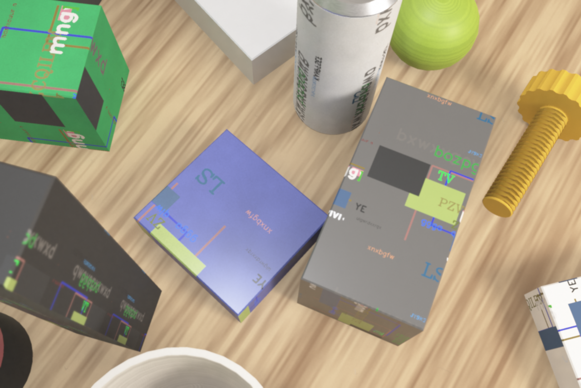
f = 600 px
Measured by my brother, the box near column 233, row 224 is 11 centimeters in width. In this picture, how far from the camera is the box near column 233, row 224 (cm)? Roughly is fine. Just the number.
44
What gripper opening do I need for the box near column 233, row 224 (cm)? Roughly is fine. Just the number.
11
